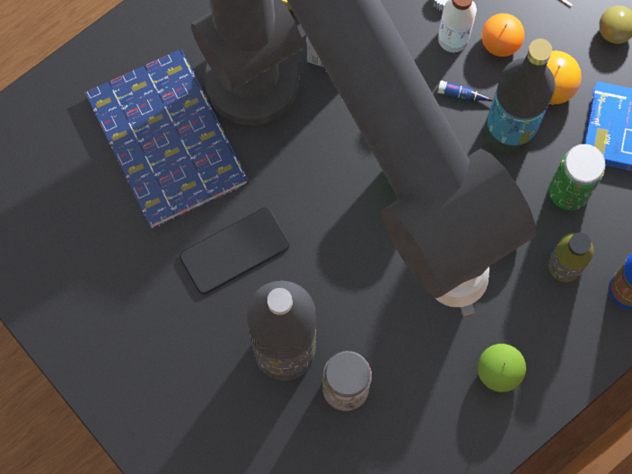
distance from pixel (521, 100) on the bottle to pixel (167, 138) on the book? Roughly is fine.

0.5 m

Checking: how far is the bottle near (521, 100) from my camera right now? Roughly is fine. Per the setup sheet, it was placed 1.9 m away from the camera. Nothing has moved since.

1.9 m

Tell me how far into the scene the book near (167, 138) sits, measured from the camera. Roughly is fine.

2.1 m

